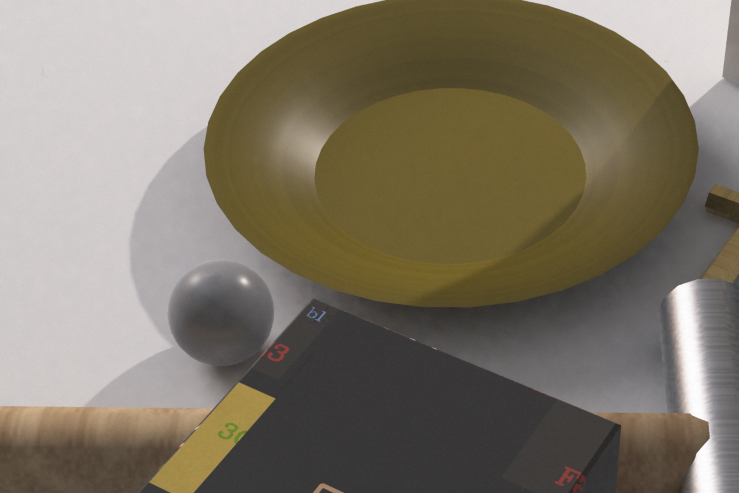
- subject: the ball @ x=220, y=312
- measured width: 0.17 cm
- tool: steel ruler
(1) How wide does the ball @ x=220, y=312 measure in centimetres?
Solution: Roughly 3 cm. The 0.17 cm figure must have the wrong number or unit.
